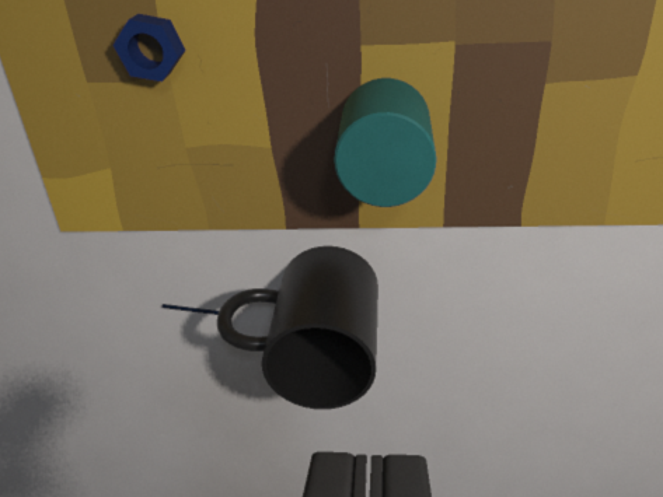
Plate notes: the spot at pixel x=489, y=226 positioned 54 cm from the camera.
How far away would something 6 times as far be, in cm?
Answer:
324 cm.
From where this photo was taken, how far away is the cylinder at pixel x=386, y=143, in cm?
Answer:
Approximately 42.2 cm.
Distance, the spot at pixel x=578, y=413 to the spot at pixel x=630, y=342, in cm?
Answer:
Approximately 10.7 cm.
